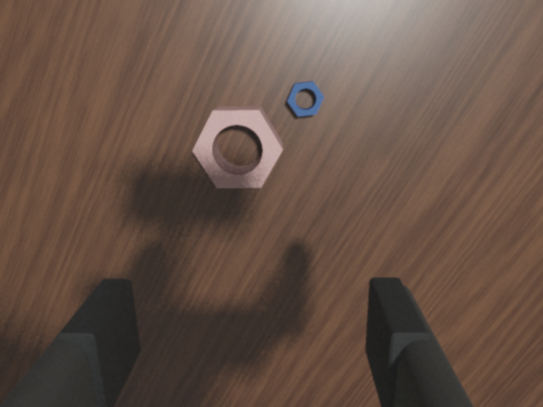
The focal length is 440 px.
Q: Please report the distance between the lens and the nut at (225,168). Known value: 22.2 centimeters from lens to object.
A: 22.2 centimeters
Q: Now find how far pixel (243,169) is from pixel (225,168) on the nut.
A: approx. 1.1 centimeters
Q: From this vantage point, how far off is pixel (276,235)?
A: approx. 24.9 centimeters
